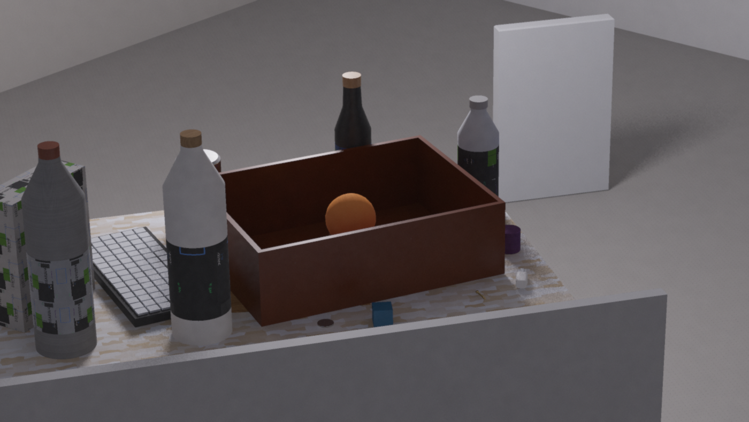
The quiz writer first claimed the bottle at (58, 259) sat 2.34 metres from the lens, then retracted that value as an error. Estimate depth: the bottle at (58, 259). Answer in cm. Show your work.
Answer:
True size ~ 31.8 cm
Edge pixels: (47, 141), (68, 358)
Size in pixels = sqrt((68 - 47)**2 + (358 - 141)**2) = 218 px
Focal length ~ 1970 px
Distance from the camera = focal length * true size / size in pixels = 1970 * 31.8 / 218 = 287.4 cm
